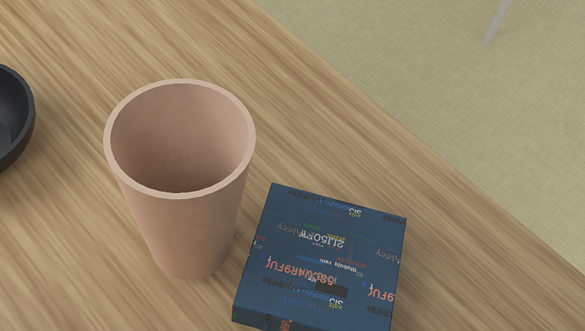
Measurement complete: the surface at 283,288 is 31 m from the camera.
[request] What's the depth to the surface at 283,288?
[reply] It looks closer to 30.7 cm, so I'd double-check that 31 m.
